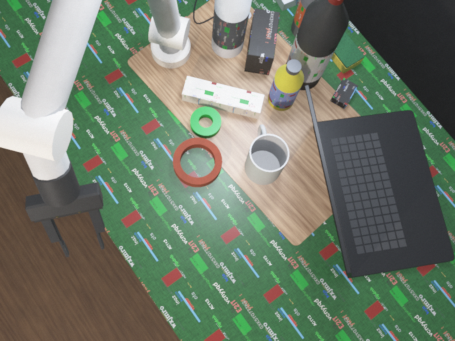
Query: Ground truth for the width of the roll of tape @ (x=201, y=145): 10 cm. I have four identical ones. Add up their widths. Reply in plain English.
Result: Going by the figure you gave, it's 40 cm.
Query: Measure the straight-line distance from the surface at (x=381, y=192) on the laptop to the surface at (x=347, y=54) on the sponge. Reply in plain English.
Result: The Euclidean distance from the surface at (x=381, y=192) on the laptop to the surface at (x=347, y=54) on the sponge measures 31.7 cm.
